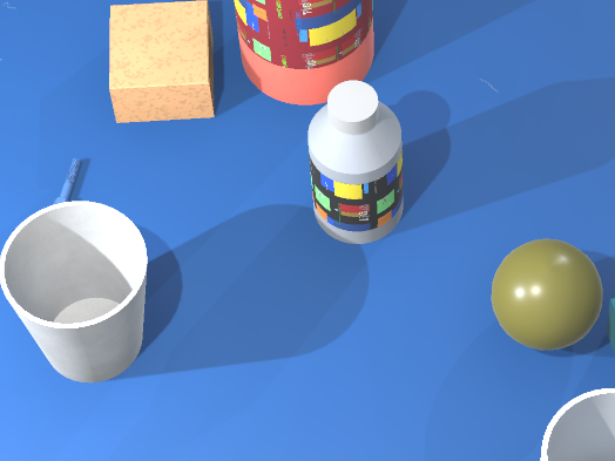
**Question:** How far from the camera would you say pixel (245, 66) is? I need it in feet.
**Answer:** 4.8

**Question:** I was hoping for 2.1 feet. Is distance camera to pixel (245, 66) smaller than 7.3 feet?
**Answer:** Yes.

